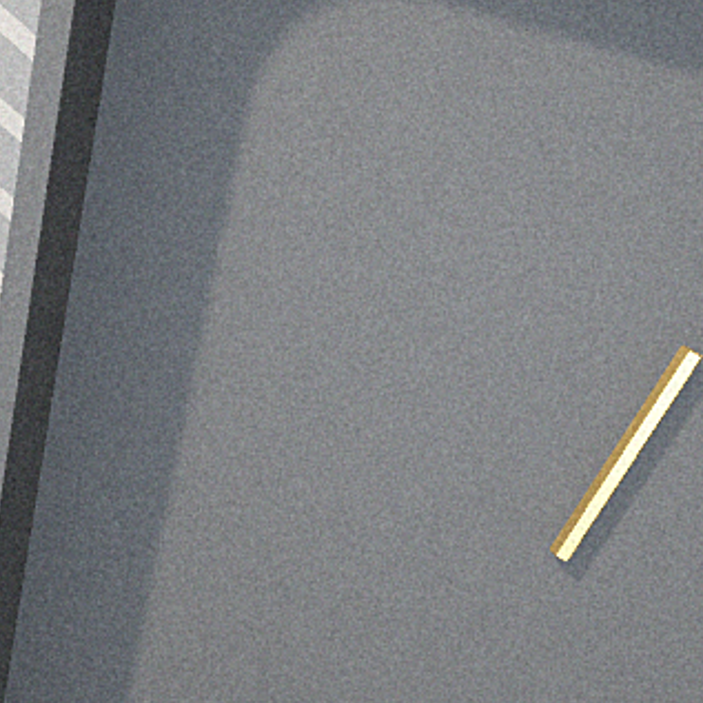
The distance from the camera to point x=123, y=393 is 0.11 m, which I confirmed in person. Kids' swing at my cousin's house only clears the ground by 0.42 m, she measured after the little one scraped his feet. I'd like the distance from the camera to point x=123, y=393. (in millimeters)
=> 110
